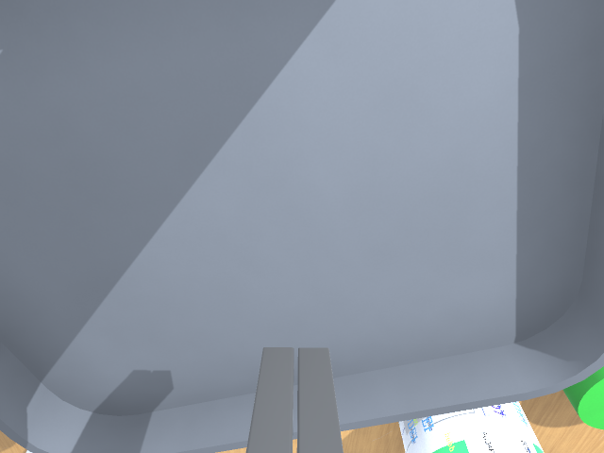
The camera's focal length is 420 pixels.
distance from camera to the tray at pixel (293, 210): 16.8 cm.
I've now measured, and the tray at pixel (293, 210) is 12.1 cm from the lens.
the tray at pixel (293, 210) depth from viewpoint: 12.1 cm.
